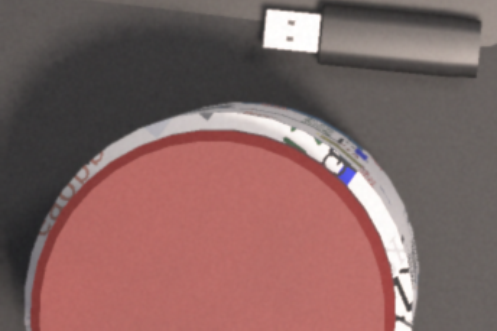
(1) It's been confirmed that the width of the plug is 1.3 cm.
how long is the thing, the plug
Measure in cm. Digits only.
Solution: 4.7
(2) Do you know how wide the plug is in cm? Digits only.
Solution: 1.3
